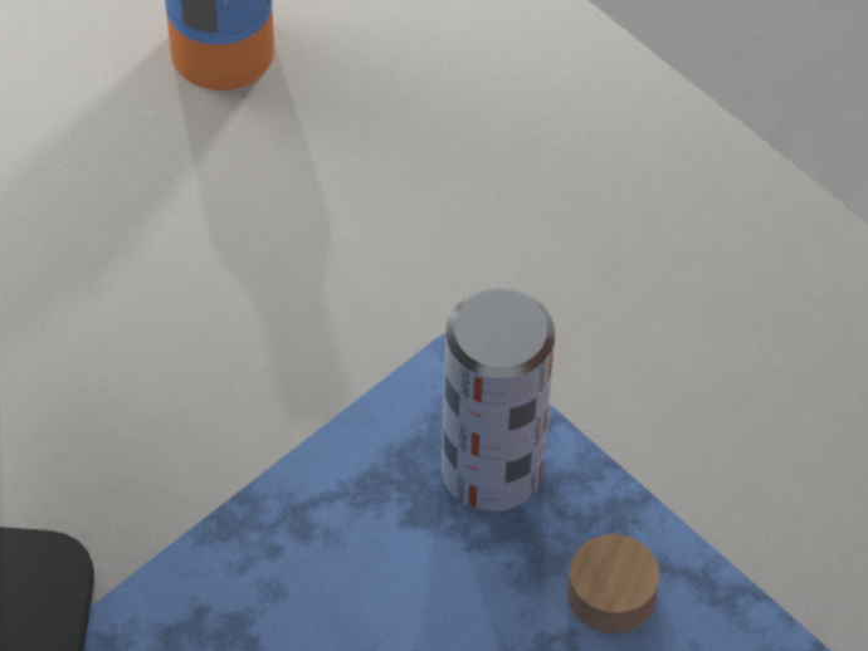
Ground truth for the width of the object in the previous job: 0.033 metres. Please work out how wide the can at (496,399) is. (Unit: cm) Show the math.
Depth ≈ 137.5 cm
Endpoints: (444, 395), (548, 403)
Size in the image = √((548 − 444)² + (403 − 395)²) = 104 px
Focal length ≈ 2800 px
Real size = depth × size in the image / focal length = 137.5 × 104 / 2800 = 5.1 cm
